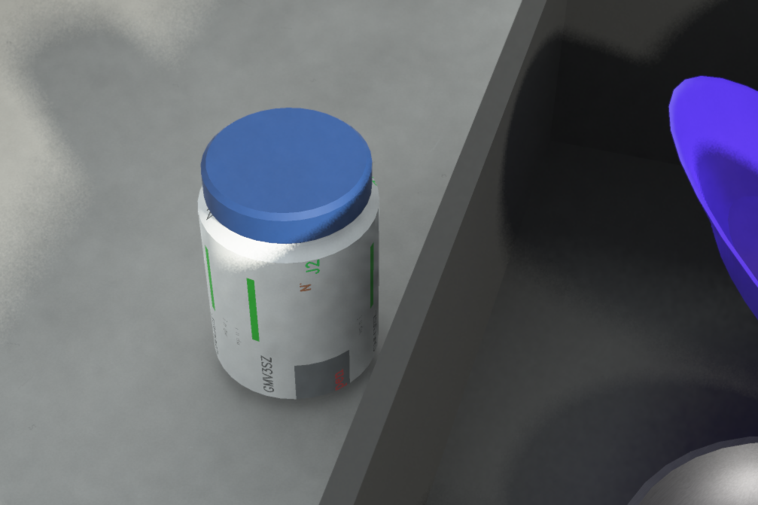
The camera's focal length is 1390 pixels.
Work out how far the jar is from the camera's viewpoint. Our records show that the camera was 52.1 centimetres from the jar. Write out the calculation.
Depth: about 52.1 cm (given)
No estimate is needed, so the answer is 52.1 cm.
